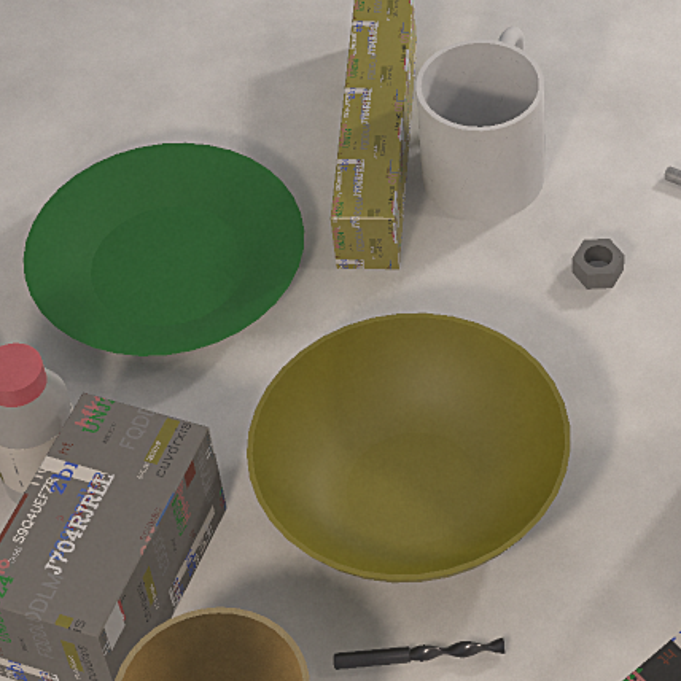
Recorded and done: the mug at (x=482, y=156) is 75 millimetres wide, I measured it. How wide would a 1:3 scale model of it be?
That comes to 25 millimetres.

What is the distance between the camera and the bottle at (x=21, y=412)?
It's 1112 millimetres away.

